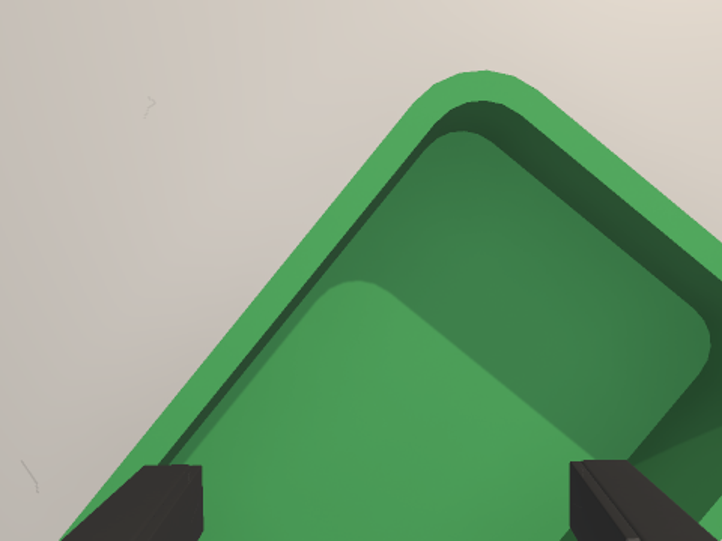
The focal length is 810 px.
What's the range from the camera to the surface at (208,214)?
282 mm
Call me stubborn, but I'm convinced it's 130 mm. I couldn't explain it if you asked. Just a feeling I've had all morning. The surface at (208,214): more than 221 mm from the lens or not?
yes
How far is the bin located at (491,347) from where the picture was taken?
277 mm
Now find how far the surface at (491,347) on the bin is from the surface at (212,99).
128 mm
